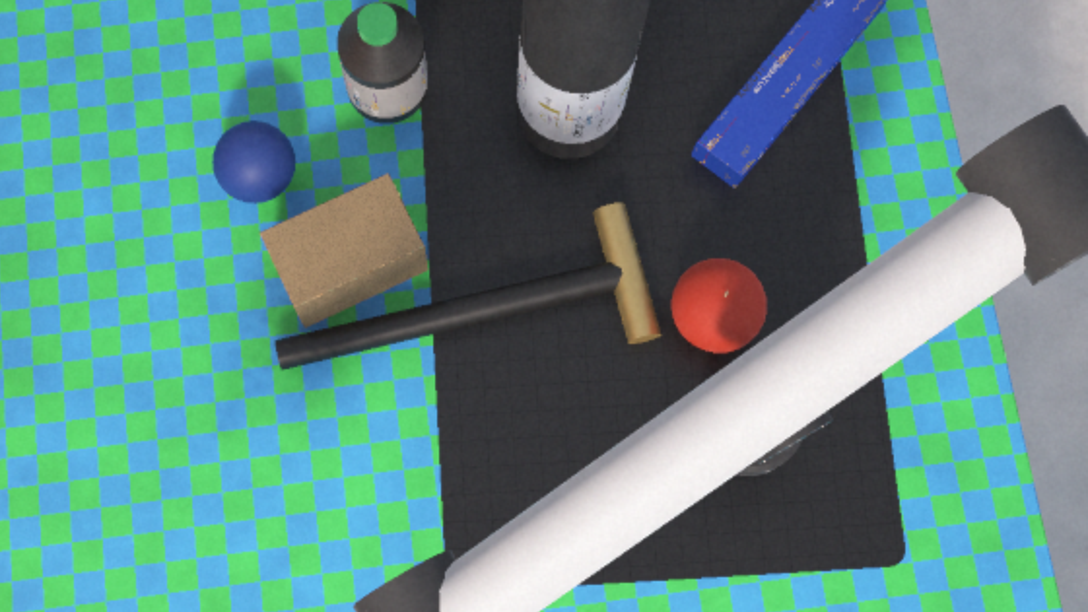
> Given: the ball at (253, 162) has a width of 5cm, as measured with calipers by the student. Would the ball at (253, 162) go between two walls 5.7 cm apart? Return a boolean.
true
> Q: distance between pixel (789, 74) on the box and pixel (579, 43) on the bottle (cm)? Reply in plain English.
It comes to 21.8 cm.
